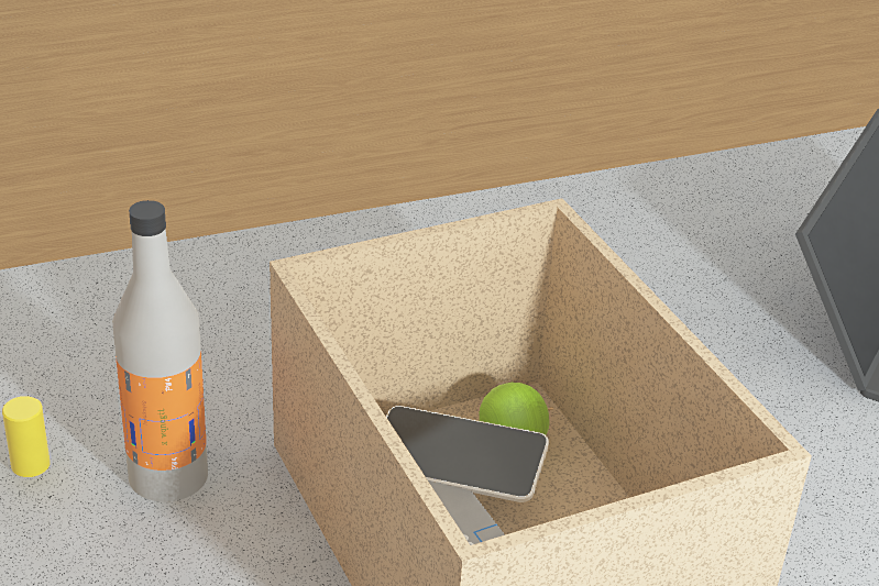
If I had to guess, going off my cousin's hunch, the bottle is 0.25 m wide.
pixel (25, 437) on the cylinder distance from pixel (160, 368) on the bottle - 0.18 m
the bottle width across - 0.07 m
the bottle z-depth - 1.31 m
